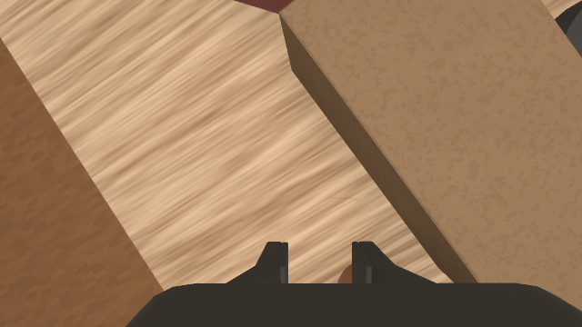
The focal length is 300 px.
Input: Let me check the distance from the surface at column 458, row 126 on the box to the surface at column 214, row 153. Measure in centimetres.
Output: approx. 16 centimetres
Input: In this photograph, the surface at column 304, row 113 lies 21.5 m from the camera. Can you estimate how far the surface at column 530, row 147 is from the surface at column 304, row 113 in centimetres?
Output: approx. 13.3 centimetres
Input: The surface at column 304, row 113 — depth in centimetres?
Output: About 21.5 centimetres, going by the photo. Is 21.5 m a typo?
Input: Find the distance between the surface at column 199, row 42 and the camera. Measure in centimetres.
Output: approx. 21.6 centimetres
